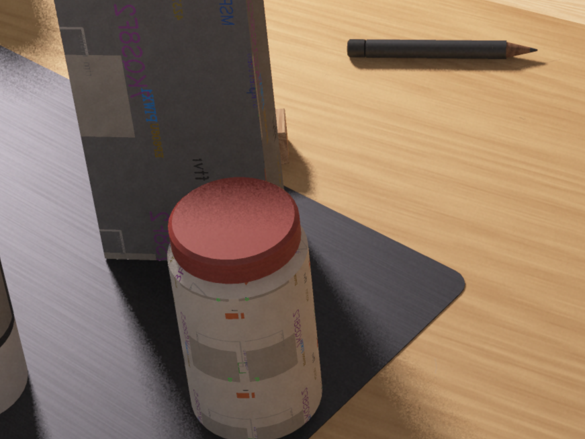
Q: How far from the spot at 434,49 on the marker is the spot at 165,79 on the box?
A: 24.7 cm.
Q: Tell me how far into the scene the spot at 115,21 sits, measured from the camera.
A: 90.2 cm.
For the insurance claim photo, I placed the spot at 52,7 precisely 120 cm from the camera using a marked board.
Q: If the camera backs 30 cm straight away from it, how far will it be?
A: 150 cm.
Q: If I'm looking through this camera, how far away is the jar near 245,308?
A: 83.9 cm.
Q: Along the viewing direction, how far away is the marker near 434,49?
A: 111.9 cm.
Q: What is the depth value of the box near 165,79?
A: 92.4 cm.
